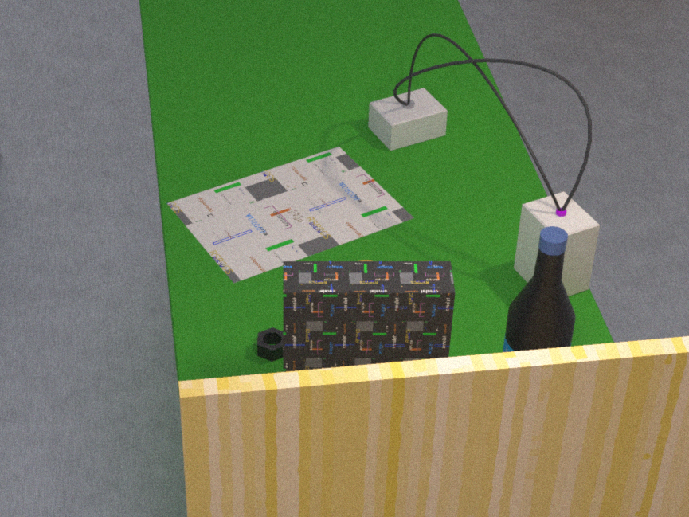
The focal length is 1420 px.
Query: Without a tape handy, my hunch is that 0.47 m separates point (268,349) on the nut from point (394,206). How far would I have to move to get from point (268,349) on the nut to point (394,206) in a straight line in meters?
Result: About 0.38 m
